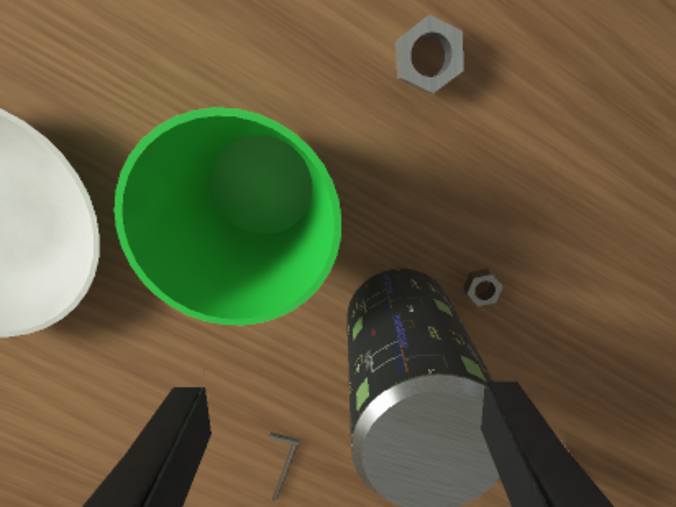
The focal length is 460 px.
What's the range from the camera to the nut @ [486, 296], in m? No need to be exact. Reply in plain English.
The depth at the nut @ [486, 296] is 0.29m.

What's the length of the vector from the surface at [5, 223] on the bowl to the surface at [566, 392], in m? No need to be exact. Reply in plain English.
The 3D distance between the surface at [5, 223] on the bowl and the surface at [566, 392] comes to 0.37m.

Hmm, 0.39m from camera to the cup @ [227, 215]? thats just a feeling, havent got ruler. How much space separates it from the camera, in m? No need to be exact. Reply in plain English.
The cup @ [227, 215] sits 0.27m from the camera.

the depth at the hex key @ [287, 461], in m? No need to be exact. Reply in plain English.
The range from the camera to the hex key @ [287, 461] is 0.33m.

